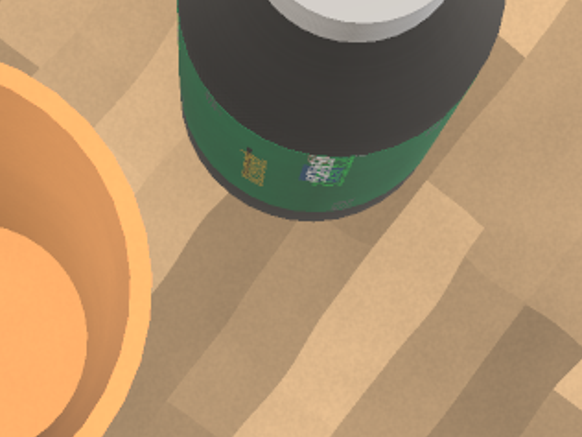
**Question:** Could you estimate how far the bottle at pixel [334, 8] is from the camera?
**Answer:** 31 centimeters

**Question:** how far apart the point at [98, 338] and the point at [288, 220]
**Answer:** 5.7 centimeters

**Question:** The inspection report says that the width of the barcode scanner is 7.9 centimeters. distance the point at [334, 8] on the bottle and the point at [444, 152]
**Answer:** 14.1 centimeters

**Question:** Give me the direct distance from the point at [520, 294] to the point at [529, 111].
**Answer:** 3.4 centimeters

